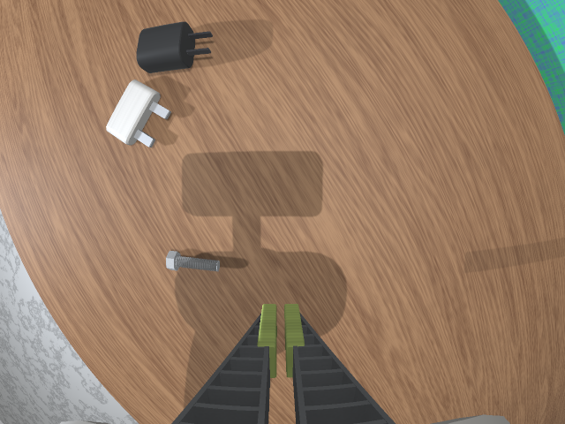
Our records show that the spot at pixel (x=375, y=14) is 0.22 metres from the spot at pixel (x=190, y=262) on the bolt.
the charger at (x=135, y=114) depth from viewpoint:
0.16 metres
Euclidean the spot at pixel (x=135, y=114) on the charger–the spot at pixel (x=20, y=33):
0.23 metres
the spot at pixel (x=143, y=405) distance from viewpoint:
0.21 metres
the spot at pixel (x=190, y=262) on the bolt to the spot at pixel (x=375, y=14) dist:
0.22 metres
